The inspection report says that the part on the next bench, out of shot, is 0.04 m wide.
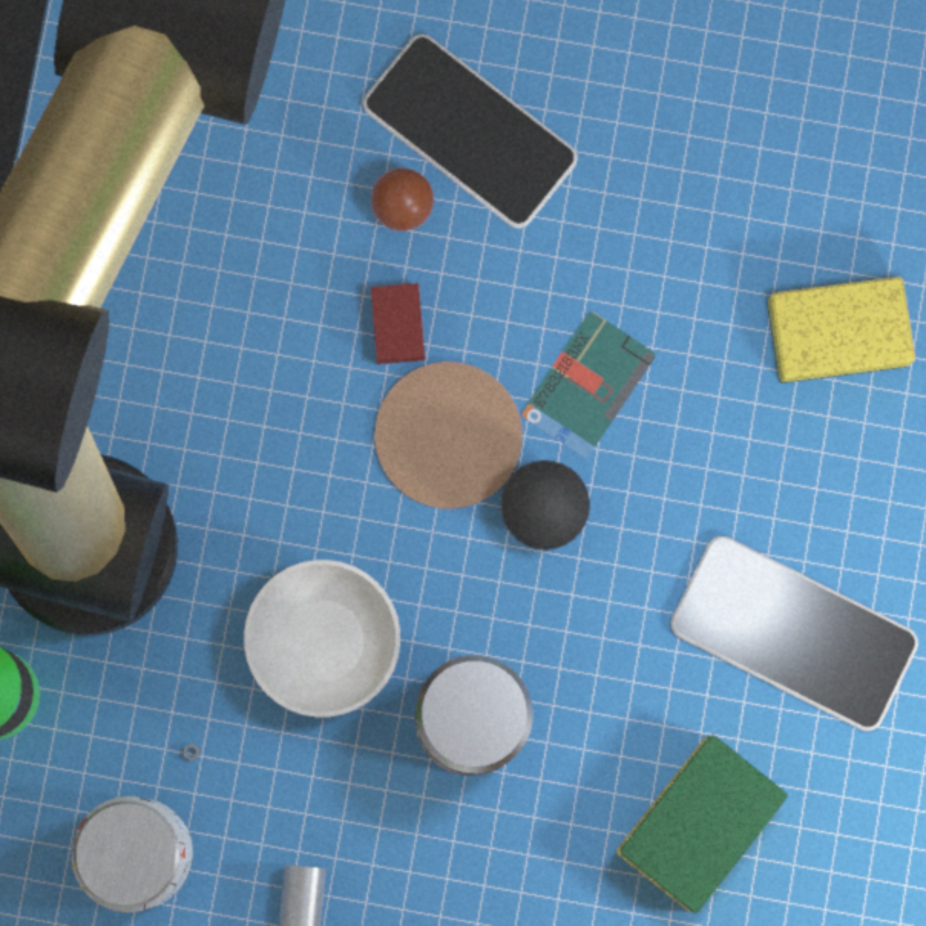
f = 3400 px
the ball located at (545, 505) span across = 0.06 m.
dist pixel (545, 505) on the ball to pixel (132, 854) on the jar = 0.35 m.
